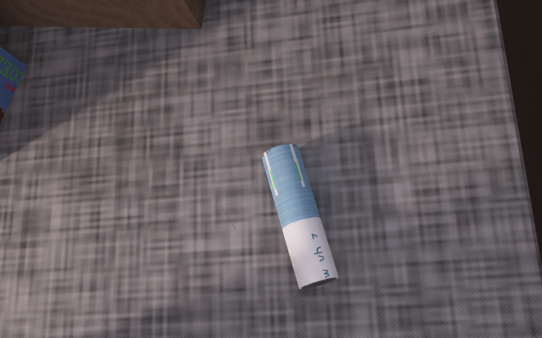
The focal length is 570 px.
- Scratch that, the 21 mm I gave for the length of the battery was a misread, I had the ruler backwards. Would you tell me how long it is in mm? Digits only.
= 66
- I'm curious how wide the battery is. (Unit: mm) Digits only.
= 18
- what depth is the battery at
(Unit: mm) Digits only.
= 252
